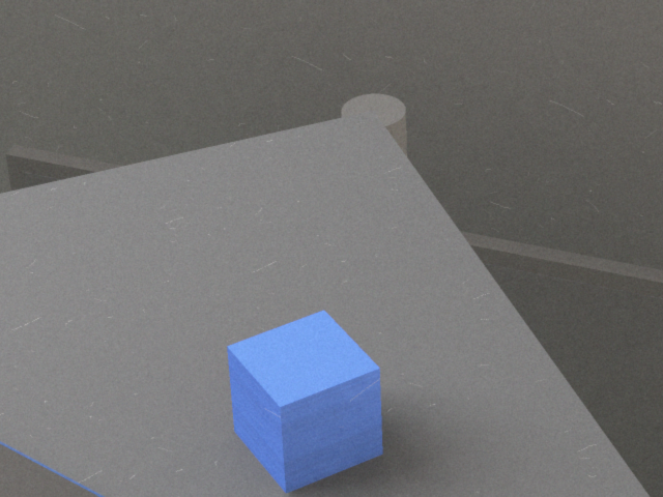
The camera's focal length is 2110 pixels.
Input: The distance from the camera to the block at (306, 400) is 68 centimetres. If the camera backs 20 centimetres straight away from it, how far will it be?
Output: 88 centimetres.
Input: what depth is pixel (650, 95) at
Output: 134.8 centimetres.
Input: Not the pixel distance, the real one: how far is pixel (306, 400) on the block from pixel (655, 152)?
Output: 73.2 centimetres.
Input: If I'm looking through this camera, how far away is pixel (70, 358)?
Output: 76 centimetres.
